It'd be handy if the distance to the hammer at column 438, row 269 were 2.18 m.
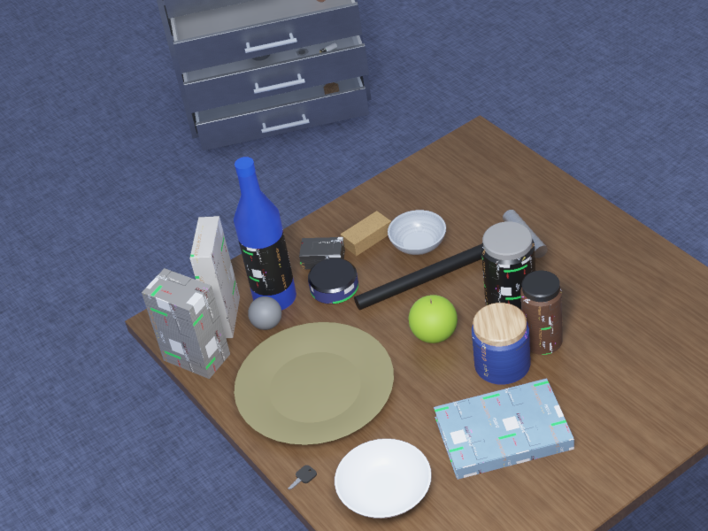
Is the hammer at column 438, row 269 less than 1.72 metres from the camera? nope
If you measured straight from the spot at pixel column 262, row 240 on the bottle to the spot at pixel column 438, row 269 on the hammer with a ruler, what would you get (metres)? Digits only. 0.32
